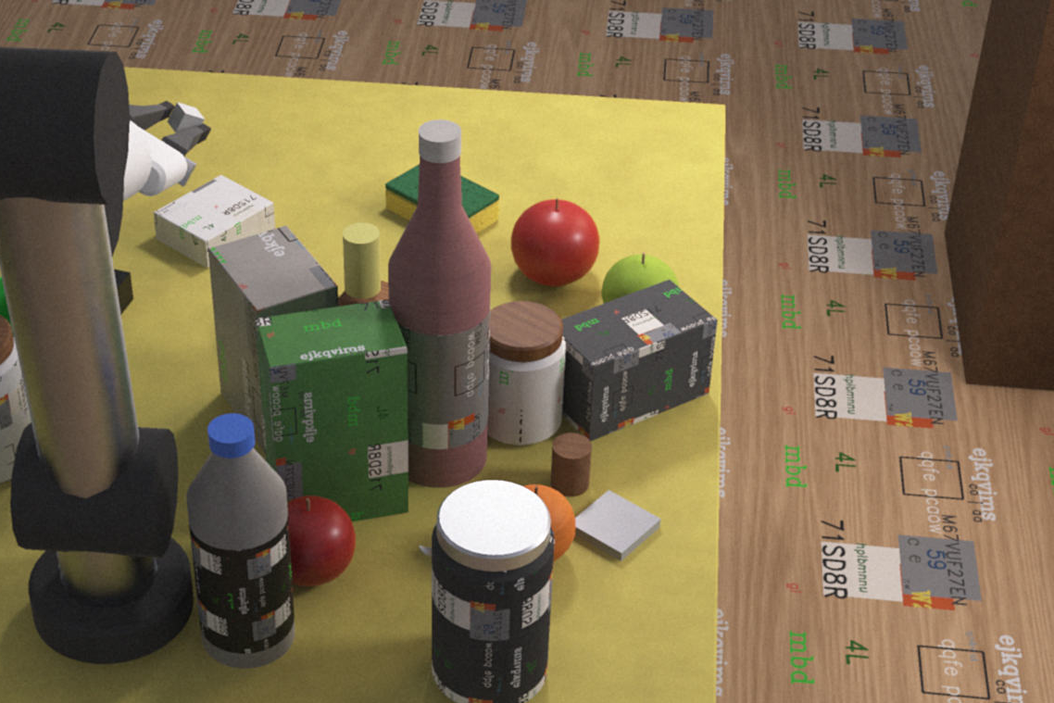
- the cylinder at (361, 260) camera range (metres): 1.49
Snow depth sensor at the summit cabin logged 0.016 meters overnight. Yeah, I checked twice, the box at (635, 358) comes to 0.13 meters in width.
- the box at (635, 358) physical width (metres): 0.13
